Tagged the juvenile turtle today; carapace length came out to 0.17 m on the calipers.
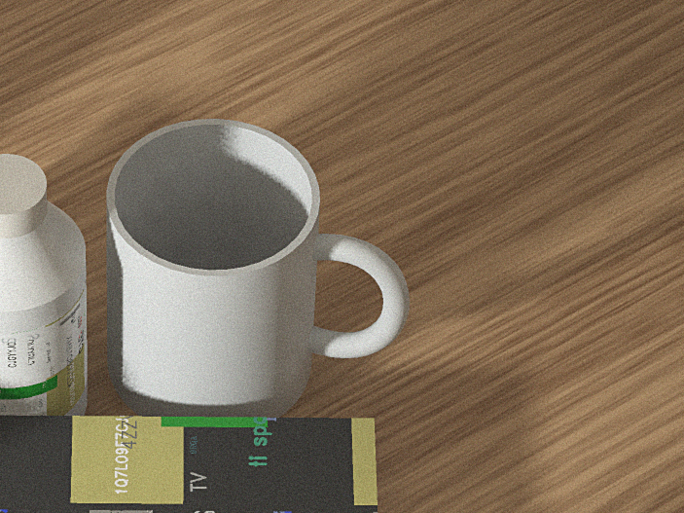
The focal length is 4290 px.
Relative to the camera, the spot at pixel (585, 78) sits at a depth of 1.77 m.
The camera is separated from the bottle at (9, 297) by 1.56 m.
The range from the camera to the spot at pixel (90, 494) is 1.58 m.
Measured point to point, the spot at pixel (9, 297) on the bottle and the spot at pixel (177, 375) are 0.08 m apart.
